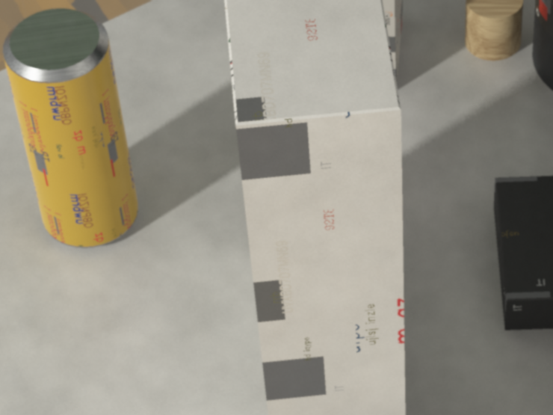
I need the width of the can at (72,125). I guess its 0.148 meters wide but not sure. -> 0.051 meters wide.
